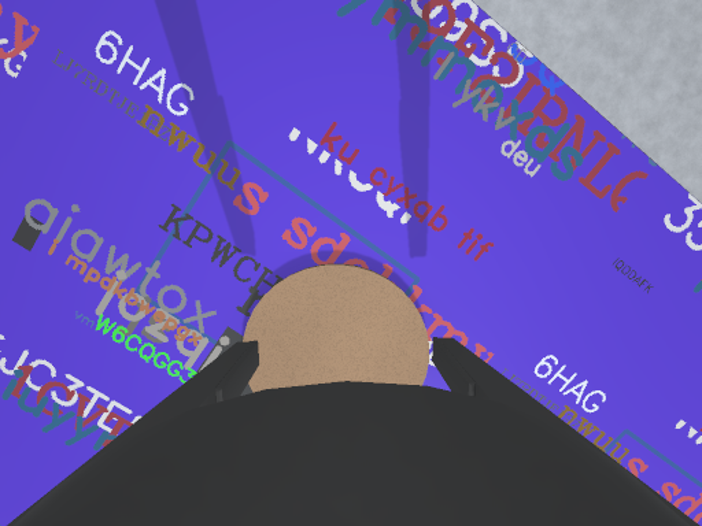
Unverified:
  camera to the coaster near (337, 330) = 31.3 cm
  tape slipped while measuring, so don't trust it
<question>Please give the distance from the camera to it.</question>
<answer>Measured from the camera, the coaster near (337, 330) is 13.6 cm away.</answer>
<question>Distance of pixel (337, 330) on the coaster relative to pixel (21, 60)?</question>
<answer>From pixel (337, 330) on the coaster to pixel (21, 60) it is 19.2 cm.</answer>
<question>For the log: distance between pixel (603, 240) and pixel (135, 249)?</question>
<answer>The 3D distance between pixel (603, 240) and pixel (135, 249) comes to 23.9 cm.</answer>
